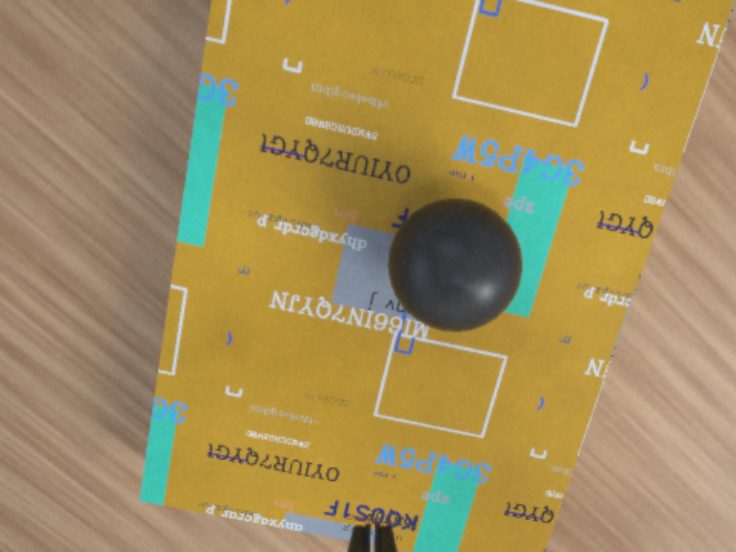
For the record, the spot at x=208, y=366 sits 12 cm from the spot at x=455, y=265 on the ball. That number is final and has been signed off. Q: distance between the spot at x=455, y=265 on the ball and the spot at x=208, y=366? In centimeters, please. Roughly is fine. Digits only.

12

